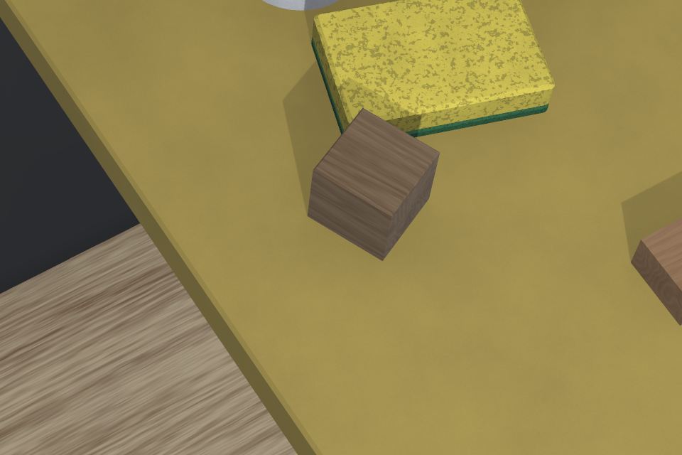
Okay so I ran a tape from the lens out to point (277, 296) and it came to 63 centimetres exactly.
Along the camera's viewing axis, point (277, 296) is 63 centimetres out.
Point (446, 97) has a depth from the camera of 65.9 centimetres.
